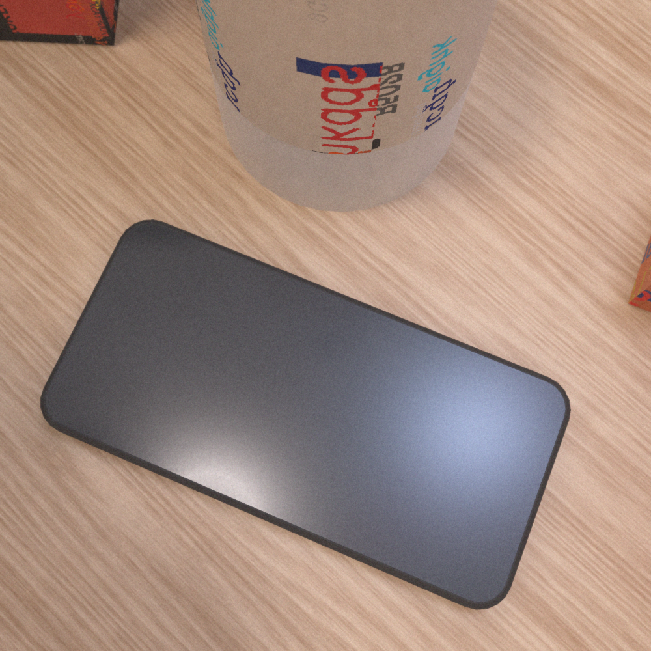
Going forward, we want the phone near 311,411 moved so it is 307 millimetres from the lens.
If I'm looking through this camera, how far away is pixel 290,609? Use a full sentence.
Pixel 290,609 is at a depth of 239 millimetres.

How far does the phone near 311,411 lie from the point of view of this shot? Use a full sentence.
The camera is separated from the phone near 311,411 by 244 millimetres.

